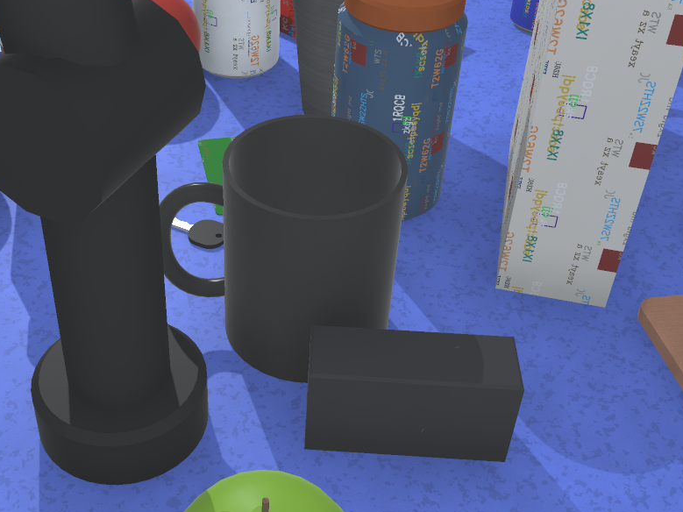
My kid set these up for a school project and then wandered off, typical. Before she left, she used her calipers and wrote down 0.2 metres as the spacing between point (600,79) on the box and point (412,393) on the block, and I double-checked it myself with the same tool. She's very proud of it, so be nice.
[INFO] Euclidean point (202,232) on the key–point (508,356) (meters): 0.246
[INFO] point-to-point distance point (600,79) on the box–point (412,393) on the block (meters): 0.2
